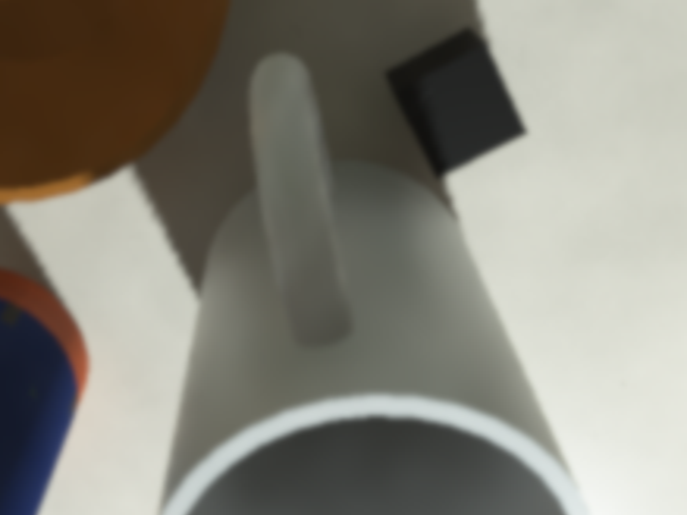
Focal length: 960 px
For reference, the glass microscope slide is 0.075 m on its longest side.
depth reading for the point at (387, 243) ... 0.183 m.
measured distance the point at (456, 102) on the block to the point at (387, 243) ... 0.04 m.
